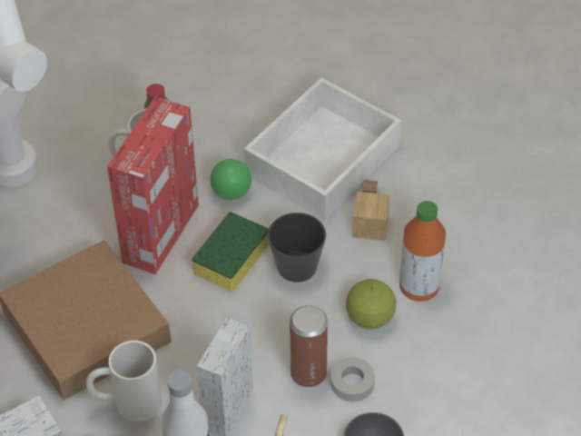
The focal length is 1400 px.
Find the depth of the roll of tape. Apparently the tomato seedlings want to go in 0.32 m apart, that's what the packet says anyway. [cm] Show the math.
Real span ≈ 6.2 cm
Edges: (330, 379), (374, 379)
Span in pixels = 374 - 330 = 44 px
Depth = focal length · real span / span in pixels = 1400 · 6.2 / 44 = 197.3 cm
